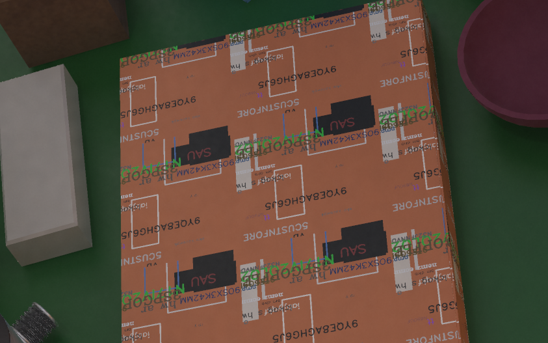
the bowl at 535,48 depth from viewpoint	36.9 inches.
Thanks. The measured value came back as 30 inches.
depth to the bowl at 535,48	30 inches.
